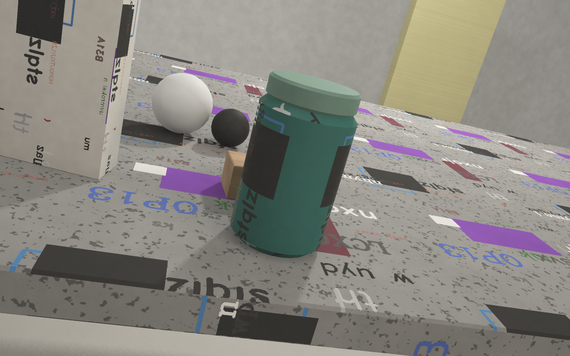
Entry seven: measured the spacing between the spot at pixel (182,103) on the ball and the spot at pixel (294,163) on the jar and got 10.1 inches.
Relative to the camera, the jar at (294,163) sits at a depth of 12.9 inches.
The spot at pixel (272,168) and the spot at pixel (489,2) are 86.5 inches apart.
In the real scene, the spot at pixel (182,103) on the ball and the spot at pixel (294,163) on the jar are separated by 10.1 inches, point to point.
